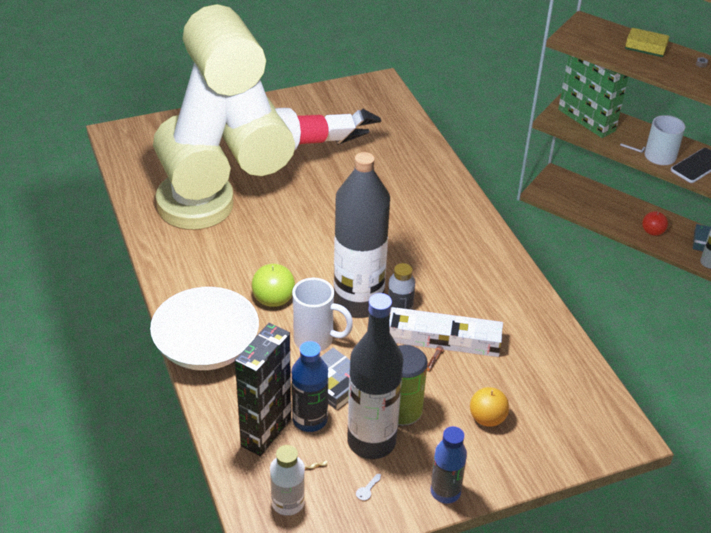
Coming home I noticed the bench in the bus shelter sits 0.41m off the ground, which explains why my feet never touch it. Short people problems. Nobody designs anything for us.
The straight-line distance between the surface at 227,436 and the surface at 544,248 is 1.63m.
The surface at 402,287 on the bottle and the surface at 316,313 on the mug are 0.17m apart.
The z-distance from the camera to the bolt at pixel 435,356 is 1.81m.
